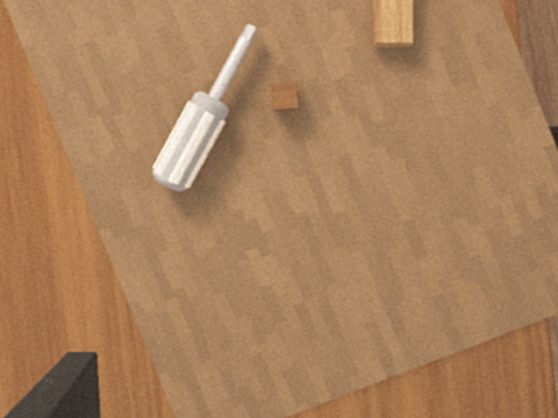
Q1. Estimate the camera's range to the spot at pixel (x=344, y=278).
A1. 40.7 cm.

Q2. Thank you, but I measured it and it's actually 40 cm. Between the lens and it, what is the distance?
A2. 40 cm.

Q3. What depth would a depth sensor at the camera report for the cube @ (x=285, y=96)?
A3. 37.1 cm.

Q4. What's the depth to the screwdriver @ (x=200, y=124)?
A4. 36.7 cm.

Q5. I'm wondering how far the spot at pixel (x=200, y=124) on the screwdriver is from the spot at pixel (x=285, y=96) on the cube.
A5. 5.7 cm.

